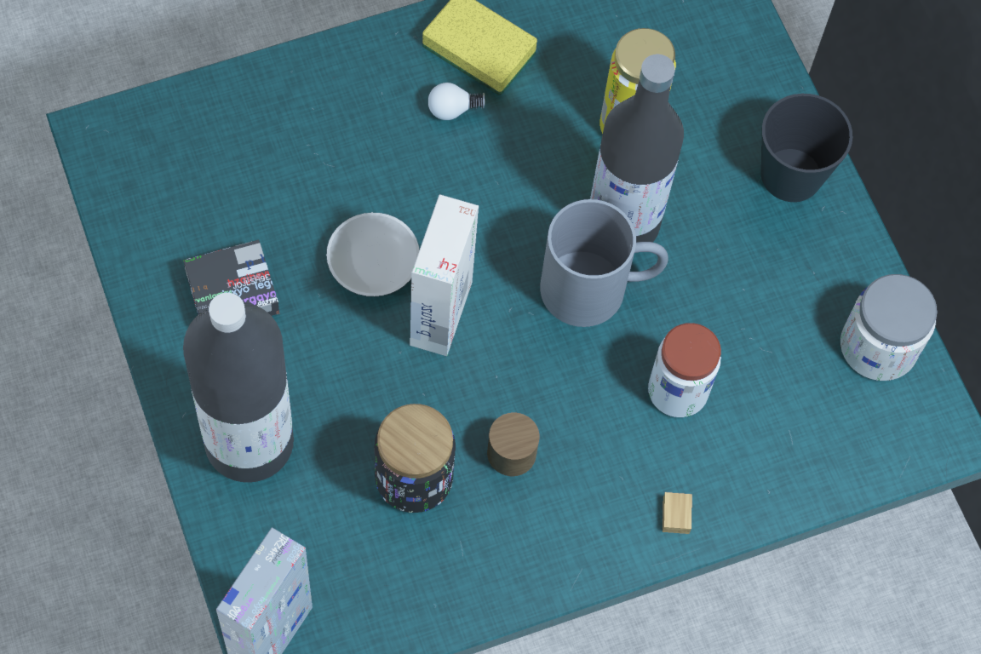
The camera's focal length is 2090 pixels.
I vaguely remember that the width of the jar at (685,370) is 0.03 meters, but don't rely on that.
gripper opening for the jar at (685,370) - 0.06 meters
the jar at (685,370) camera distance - 1.97 meters
